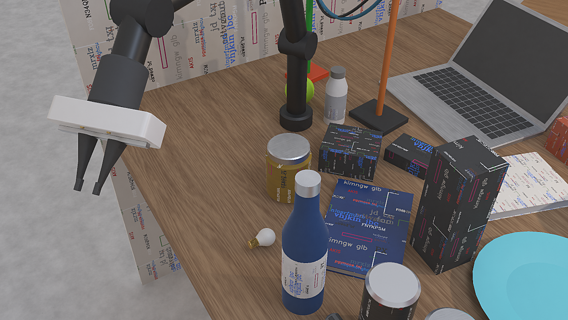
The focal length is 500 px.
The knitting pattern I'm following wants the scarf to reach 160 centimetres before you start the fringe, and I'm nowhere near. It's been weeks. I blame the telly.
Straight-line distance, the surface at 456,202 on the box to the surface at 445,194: 2.2 centimetres.
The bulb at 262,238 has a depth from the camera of 77.8 centimetres.
